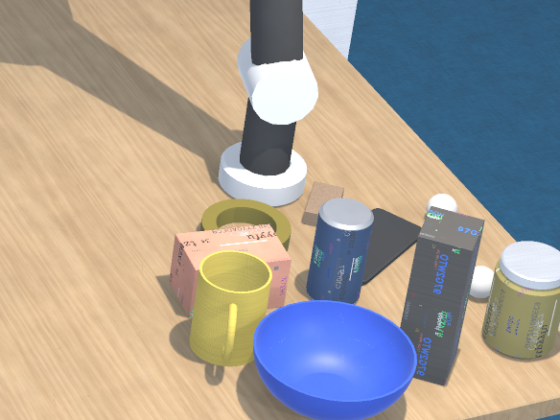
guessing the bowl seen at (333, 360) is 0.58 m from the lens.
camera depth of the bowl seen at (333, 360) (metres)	2.94
